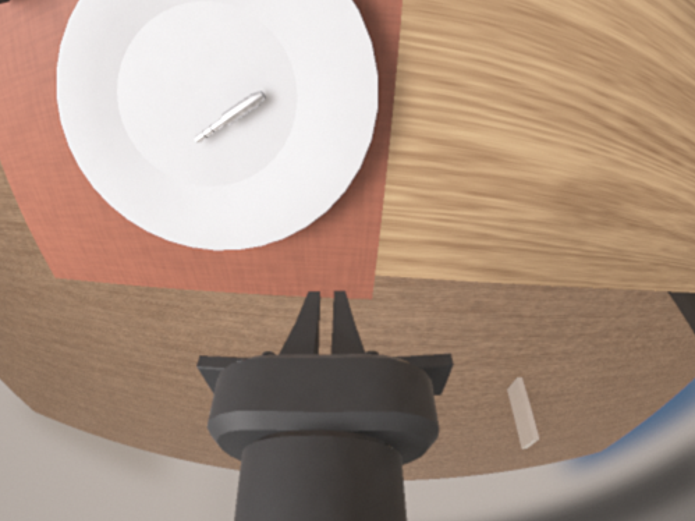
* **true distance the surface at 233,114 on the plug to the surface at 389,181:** 126 millimeters
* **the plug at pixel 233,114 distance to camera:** 215 millimeters
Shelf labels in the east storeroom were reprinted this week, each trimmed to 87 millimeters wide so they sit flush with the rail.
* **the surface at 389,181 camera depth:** 266 millimeters
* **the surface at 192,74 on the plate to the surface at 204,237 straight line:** 135 millimeters
